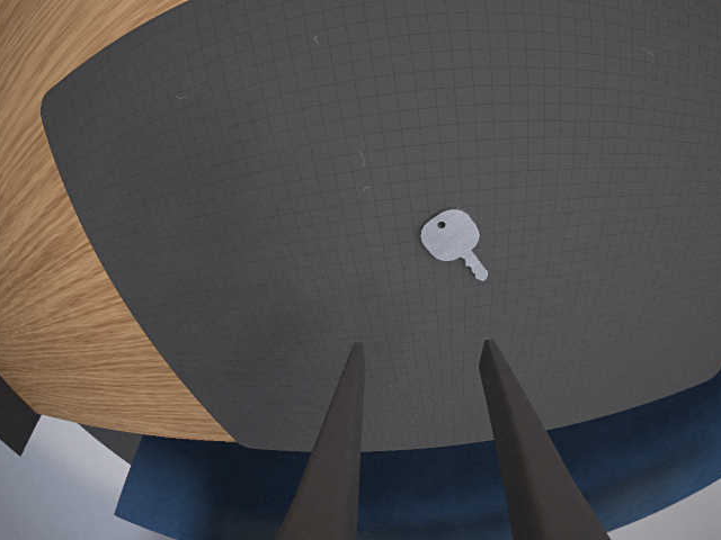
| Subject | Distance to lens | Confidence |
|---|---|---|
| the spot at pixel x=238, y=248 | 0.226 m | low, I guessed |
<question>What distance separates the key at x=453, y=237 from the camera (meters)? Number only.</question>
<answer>0.162</answer>
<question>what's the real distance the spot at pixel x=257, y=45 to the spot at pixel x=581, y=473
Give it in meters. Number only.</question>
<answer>0.672</answer>
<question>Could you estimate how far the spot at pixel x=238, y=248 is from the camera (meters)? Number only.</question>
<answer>0.18</answer>
